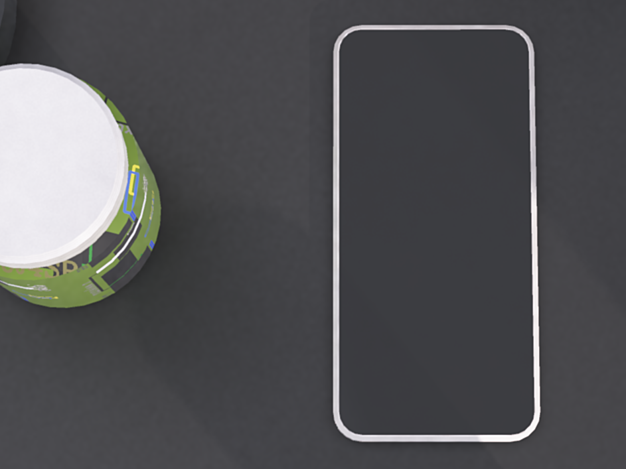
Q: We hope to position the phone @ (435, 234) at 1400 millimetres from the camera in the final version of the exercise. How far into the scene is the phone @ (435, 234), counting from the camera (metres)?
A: roughly 0.686 m
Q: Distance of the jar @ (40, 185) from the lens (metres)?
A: roughly 0.599 m
